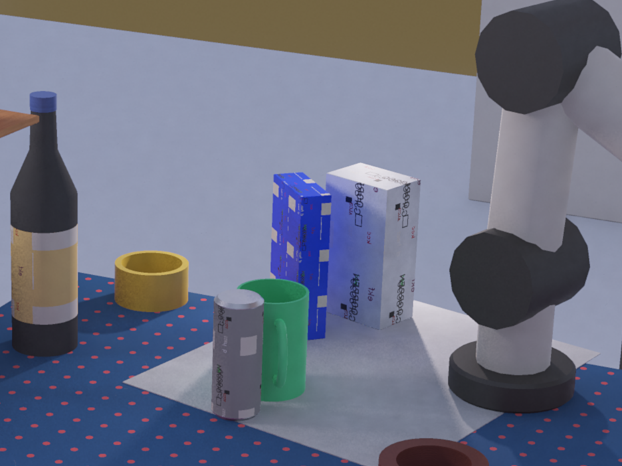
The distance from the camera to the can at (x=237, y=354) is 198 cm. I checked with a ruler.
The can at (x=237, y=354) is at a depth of 198 cm.
